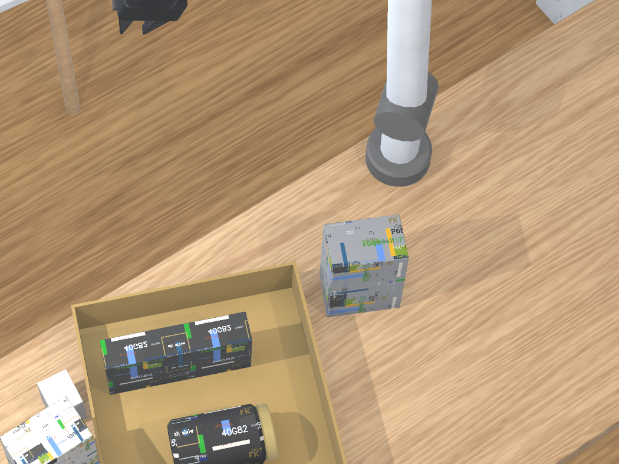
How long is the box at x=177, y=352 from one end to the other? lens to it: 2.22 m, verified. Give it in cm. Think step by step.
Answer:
Distance from the camera = 222.0 cm (as stated)
Opposite edges: (105, 367), (251, 338)
Size in pixels = sqrt((251 - 105)^2 + (367 - 338)^2) = 149 px
Focal length ≈ 1760 px
Actual size = distance from the camera * size in pixels / focal length = 222.0 * 149 / 1760 = 18.8 cm
